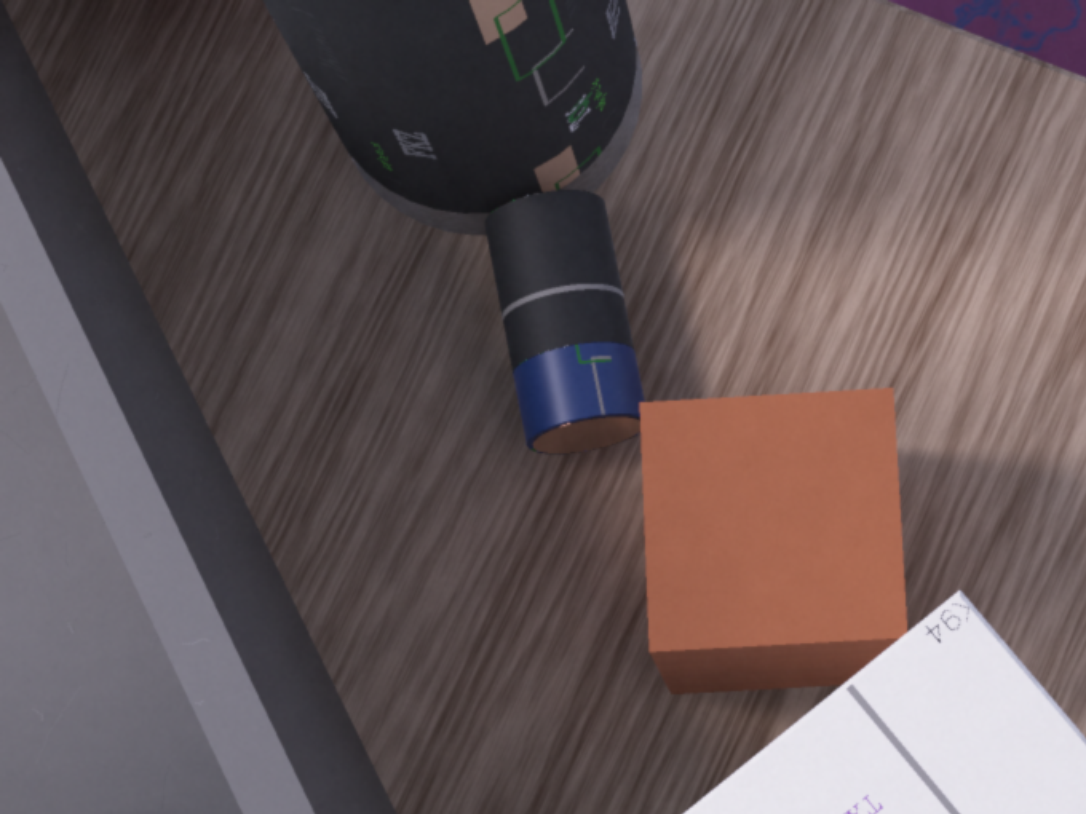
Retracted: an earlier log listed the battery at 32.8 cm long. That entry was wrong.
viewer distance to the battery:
60.8 cm
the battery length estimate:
5.4 cm
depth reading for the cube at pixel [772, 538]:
57.2 cm
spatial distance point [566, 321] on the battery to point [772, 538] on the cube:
7.2 cm
